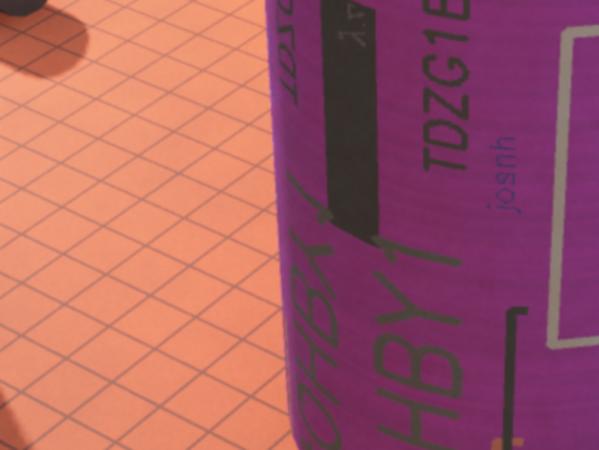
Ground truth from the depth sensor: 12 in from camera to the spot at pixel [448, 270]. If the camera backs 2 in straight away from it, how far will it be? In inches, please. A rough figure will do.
14 in
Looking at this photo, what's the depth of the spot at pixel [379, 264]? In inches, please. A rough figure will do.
12 in
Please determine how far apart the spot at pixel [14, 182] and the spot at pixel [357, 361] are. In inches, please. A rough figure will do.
6 in
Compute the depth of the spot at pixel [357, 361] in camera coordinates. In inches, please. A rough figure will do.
13 in
